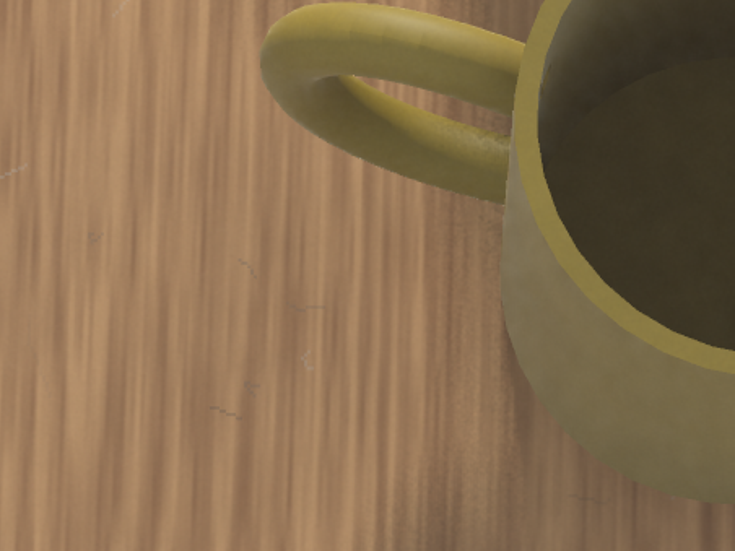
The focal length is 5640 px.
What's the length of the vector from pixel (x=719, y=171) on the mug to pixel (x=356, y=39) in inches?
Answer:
3.5 in
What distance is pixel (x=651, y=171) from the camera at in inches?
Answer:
32.3 in
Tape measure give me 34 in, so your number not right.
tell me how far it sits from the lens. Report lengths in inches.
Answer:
34 in
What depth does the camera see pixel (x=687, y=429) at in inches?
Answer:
31.8 in
